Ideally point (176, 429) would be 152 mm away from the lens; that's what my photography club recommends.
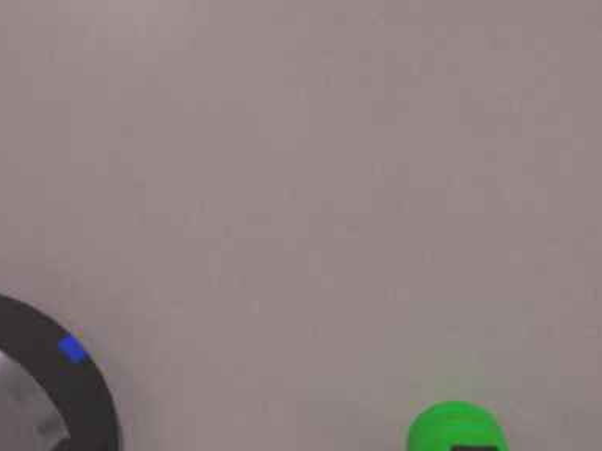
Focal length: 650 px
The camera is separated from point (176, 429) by 195 mm.
